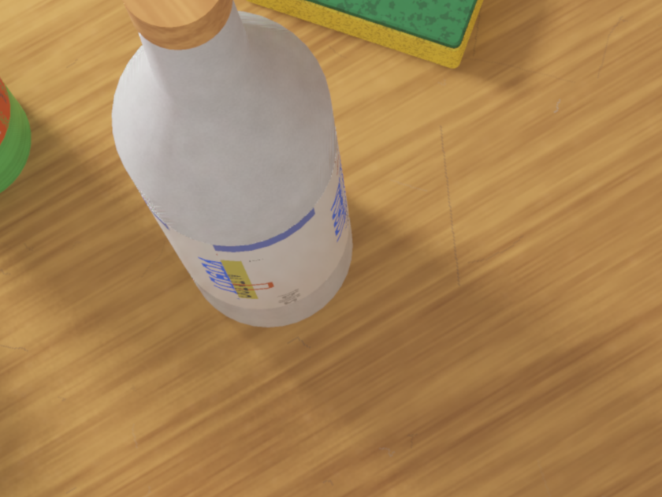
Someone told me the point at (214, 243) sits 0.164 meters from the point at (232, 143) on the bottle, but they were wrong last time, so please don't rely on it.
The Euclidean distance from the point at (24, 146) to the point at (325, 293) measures 0.158 meters.
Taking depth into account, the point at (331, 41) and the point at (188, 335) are 0.155 meters apart.
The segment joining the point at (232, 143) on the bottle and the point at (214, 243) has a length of 0.071 meters.
